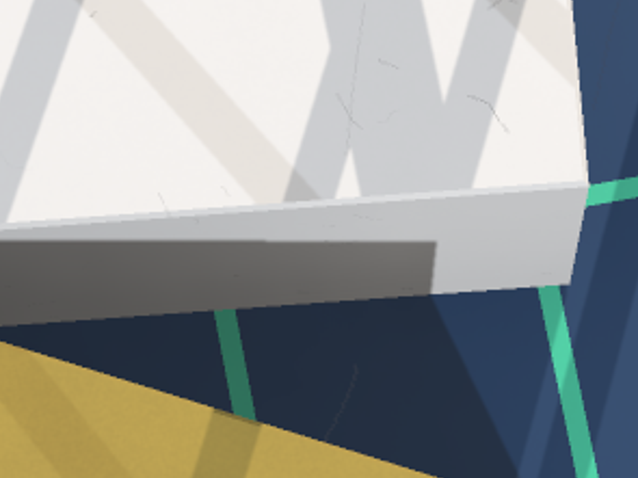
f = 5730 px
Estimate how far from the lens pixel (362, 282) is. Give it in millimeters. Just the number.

899

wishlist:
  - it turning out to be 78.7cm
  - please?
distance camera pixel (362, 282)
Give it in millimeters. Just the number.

899

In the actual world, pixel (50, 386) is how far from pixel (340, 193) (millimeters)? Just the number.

54

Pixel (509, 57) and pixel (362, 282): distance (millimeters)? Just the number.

57

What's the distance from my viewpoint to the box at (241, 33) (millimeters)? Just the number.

859

